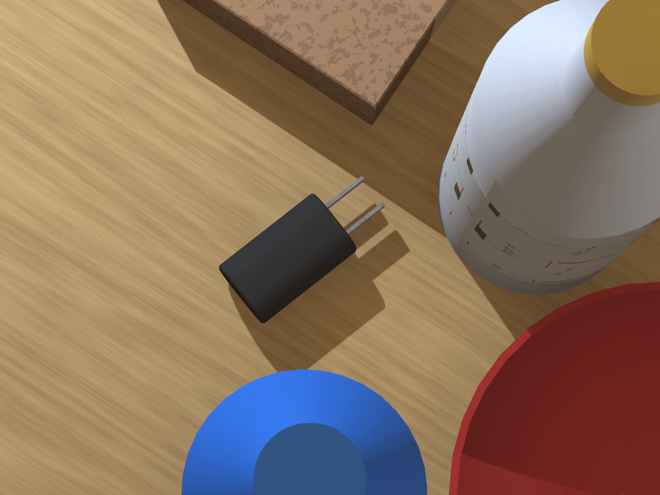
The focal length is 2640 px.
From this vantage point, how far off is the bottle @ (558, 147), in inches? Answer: It's about 31.3 inches away.
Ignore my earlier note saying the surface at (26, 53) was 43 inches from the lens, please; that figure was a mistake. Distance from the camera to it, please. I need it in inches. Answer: About 40.1 inches from the camera.
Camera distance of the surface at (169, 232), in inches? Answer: Its depth is about 39.8 inches.
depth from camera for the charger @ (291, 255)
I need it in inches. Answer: Estimated at 39 inches.
